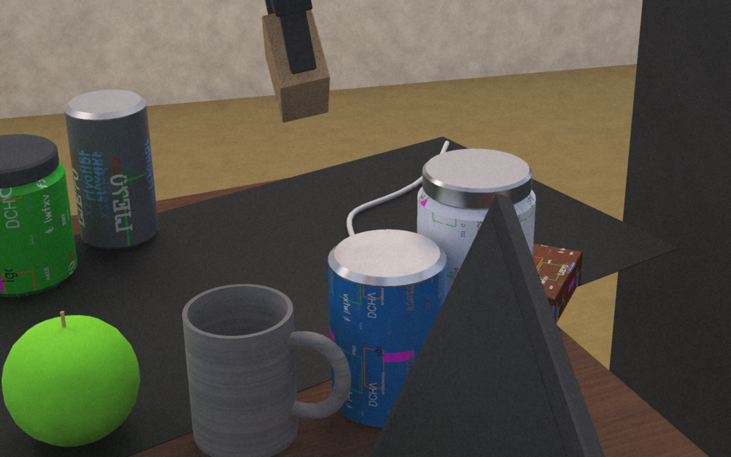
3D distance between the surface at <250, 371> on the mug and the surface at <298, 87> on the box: 191 mm
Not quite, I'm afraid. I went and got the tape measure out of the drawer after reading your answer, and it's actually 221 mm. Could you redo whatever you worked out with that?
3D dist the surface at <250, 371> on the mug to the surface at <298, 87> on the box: 221 mm
